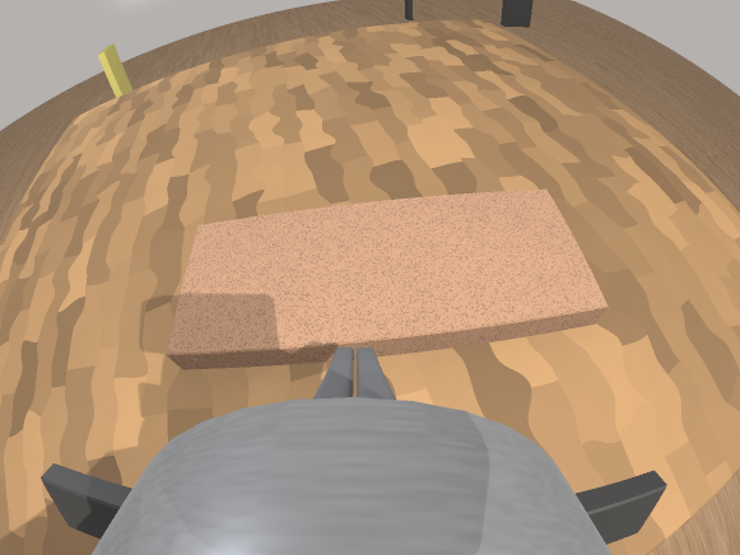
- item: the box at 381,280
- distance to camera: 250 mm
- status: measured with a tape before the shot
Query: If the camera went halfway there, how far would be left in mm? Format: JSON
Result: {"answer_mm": 125}
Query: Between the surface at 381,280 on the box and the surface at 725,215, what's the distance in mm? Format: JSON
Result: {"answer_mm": 450}
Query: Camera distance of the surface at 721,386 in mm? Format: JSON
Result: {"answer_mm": 197}
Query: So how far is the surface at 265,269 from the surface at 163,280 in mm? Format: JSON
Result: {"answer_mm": 115}
